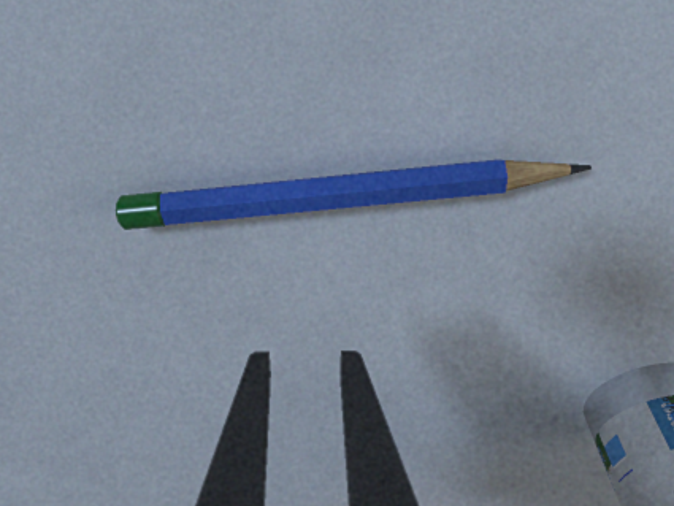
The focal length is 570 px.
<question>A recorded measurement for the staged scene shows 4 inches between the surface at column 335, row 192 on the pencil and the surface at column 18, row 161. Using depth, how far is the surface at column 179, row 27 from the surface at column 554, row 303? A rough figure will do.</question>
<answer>7 inches</answer>
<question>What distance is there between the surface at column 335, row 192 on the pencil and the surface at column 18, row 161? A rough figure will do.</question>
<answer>4 inches</answer>
